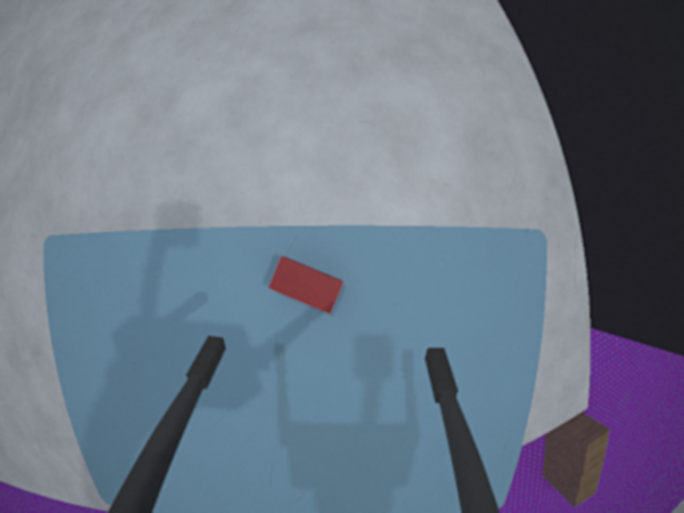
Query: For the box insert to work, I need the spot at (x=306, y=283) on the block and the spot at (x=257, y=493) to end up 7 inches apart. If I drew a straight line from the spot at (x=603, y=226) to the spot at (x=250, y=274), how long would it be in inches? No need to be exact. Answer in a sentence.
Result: The segment joining the spot at (x=603, y=226) and the spot at (x=250, y=274) has a length of 23 inches.
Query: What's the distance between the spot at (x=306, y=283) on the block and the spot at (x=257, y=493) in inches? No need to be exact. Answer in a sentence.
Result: Measured in 3D, the distance from the spot at (x=306, y=283) on the block to the spot at (x=257, y=493) is 9 inches.
